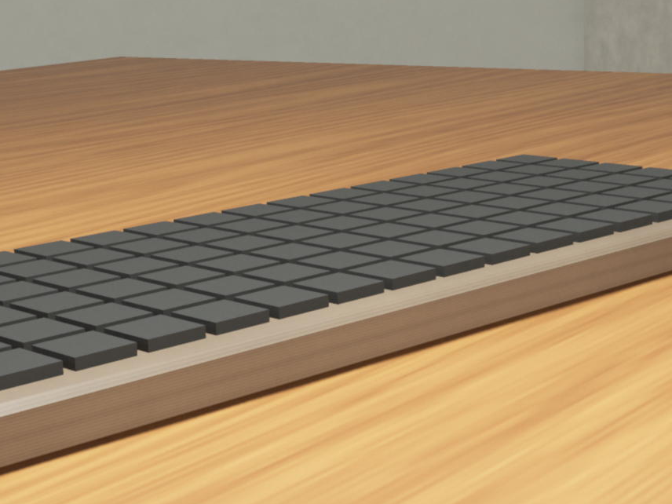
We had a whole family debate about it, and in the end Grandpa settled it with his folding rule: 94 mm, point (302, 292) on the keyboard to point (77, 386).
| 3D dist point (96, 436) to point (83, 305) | 71 mm |
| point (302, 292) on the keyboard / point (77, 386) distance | 94 mm |
